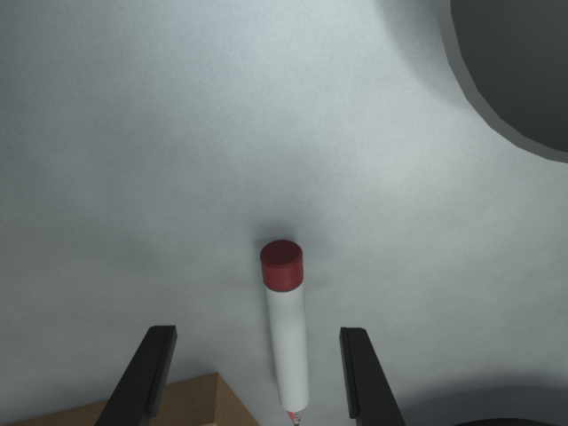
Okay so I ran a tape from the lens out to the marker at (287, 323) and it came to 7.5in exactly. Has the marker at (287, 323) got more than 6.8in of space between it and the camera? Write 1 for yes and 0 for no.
1

